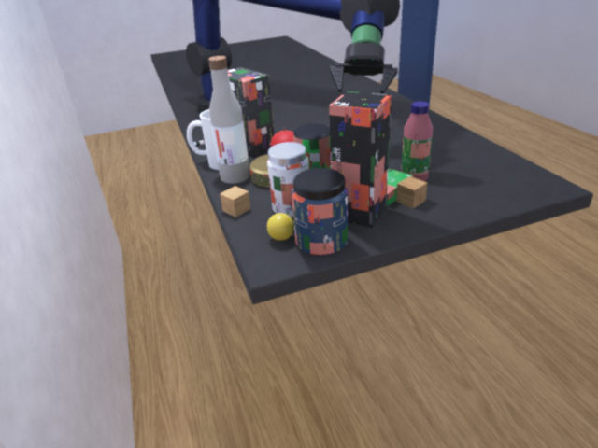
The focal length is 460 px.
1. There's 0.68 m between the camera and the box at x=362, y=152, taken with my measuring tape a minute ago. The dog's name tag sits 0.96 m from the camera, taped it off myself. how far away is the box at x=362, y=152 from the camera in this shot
0.68 m
